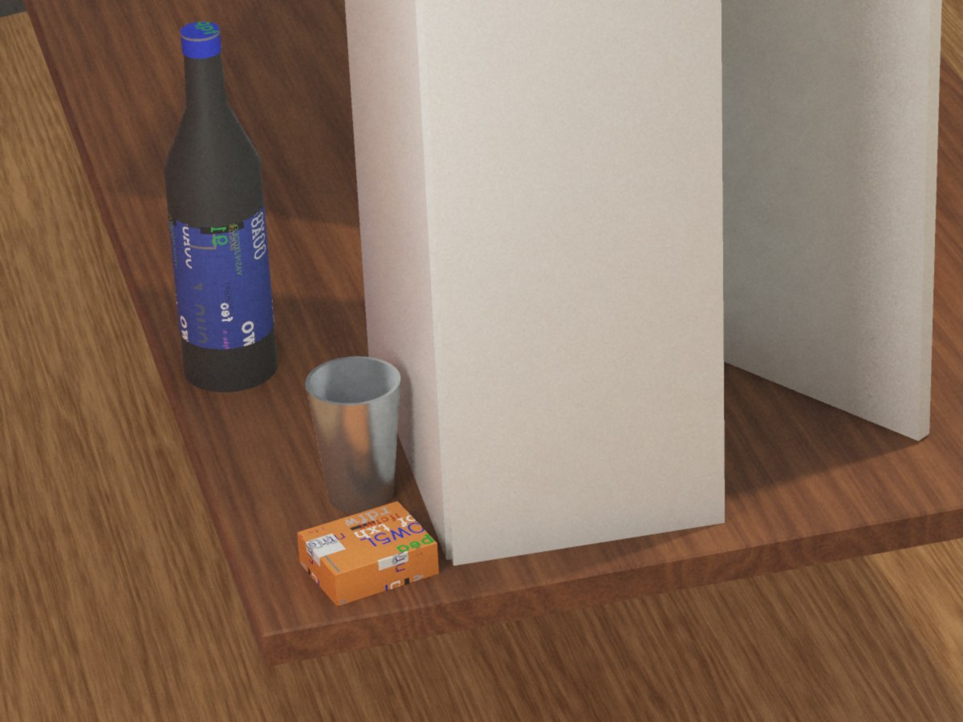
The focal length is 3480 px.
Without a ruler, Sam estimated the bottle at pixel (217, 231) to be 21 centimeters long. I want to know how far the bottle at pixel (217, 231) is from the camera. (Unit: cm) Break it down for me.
Physical size ≈ 30.7 cm
Edge pixels: (200, 21), (231, 391)
Size in the image = √((231 - 200)² + (391 - 21)²) = 371 px
Distance from the camera = focal length × physical size / size in the image = 3480 × 30.7 / 371 = 288.0 cm
